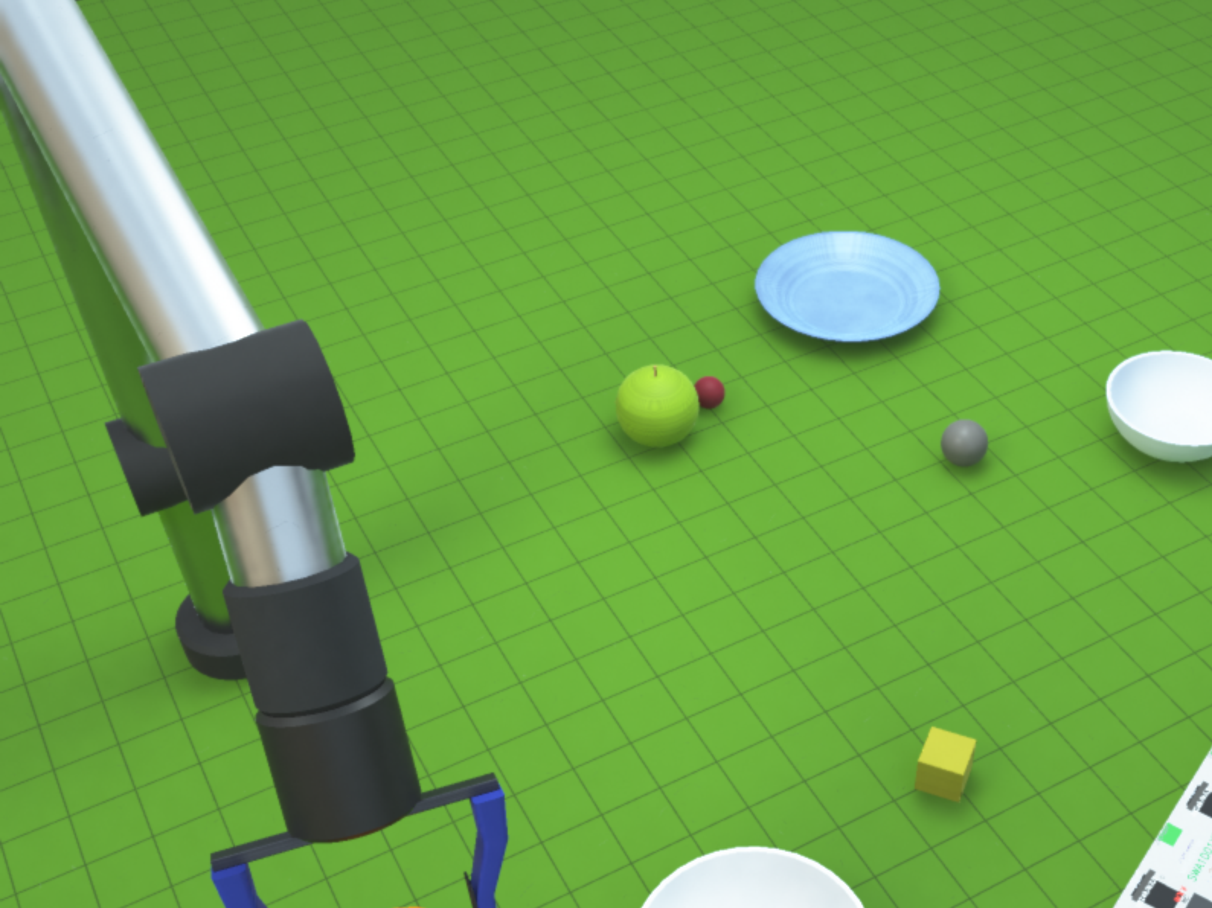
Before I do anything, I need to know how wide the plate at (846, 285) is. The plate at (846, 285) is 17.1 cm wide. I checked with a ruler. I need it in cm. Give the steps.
Real size ≈ 17.1 cm (your figure)
So the width is 17.1 cm.
